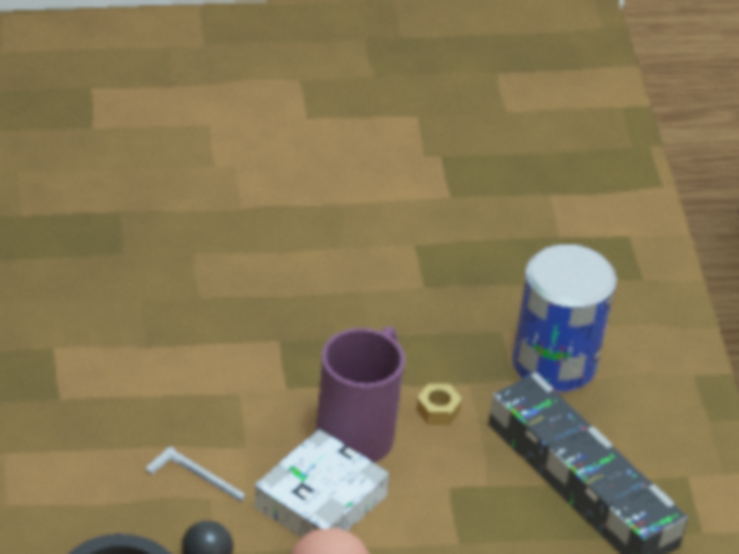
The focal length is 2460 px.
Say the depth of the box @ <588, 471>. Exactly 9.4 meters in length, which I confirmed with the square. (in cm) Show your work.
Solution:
9.4 meters can't be right, so I'll go by the picture.
Real size ≈ 20.0 cm
Opposite edges: (503, 388), (670, 551)
Size in pixels = √((670 − 503)² + (551 − 388)²) = 233 px
Depth = focal length × real size ÷ size in pixels = 2460 × 20.0 ÷ 233 = 211.2 cm
